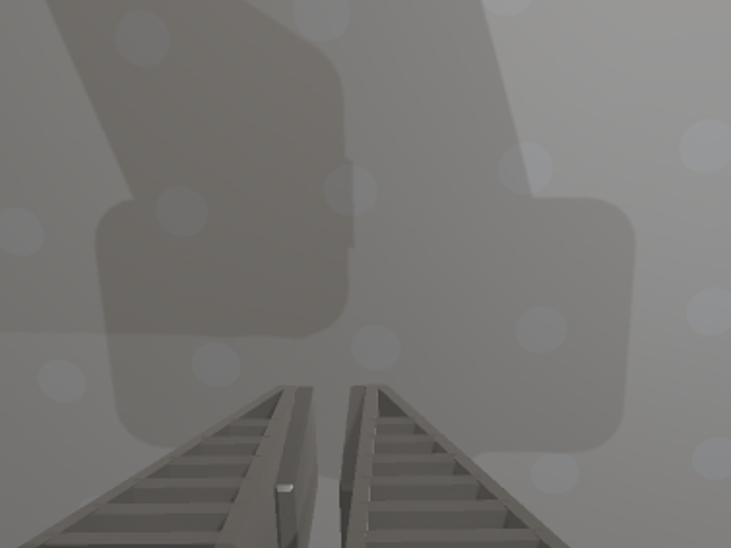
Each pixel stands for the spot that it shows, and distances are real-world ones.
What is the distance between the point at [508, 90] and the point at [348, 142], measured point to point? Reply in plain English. Going straight from the point at [508, 90] to the point at [348, 142] covers 2.8 cm.
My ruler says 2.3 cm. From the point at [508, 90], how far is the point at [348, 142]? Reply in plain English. Between the point at [508, 90] and the point at [348, 142], the distance is 2.3 cm.
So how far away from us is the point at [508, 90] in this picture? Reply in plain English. The z-distance from the camera to the point at [508, 90] is 11.4 cm.
